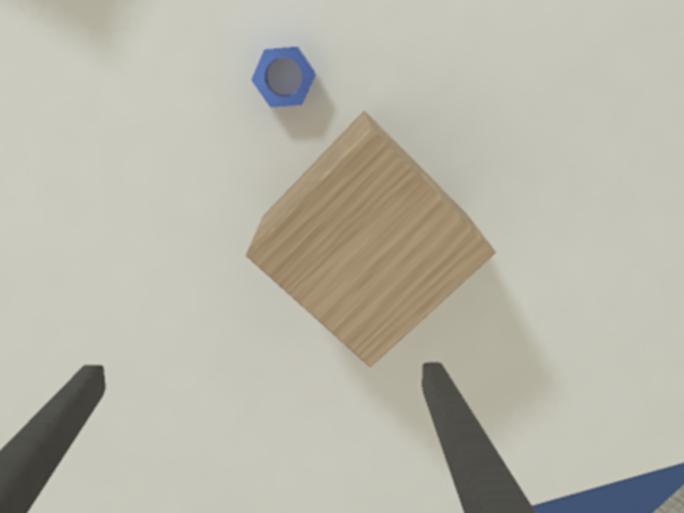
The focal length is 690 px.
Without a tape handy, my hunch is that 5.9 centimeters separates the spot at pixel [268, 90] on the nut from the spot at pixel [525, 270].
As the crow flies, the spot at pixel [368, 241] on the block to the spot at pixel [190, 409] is 10.4 centimeters.
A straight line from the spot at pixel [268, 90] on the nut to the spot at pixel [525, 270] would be 9.8 centimeters long.
